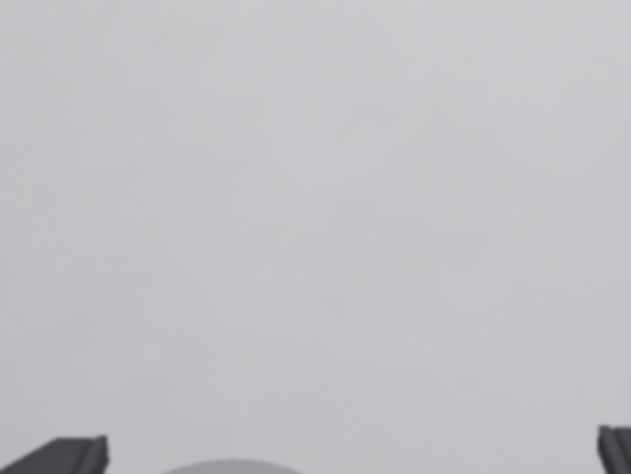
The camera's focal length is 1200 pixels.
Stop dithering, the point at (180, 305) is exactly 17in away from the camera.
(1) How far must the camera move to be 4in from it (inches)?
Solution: 13in.
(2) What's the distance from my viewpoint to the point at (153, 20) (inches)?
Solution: Roughly 21.2in.
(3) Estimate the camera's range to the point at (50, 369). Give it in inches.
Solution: Roughly 16.8in.
